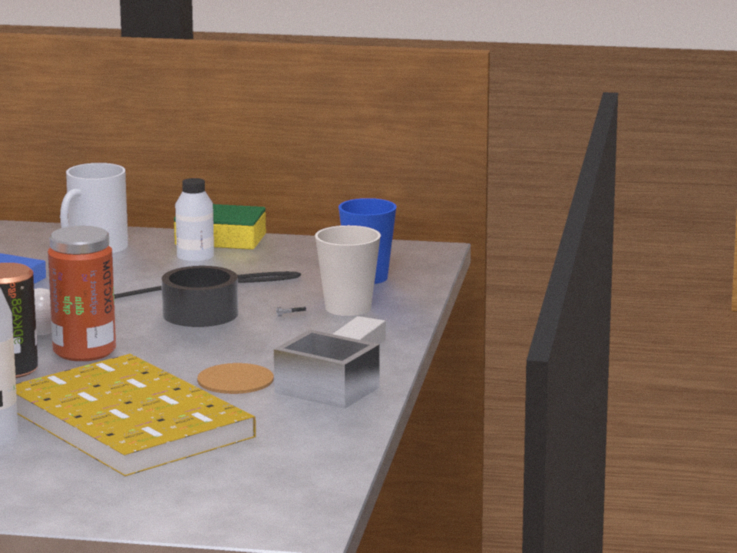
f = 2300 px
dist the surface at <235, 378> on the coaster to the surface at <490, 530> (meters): 1.3
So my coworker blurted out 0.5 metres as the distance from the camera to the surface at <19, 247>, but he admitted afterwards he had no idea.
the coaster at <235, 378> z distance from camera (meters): 2.6
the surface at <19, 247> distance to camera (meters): 3.1
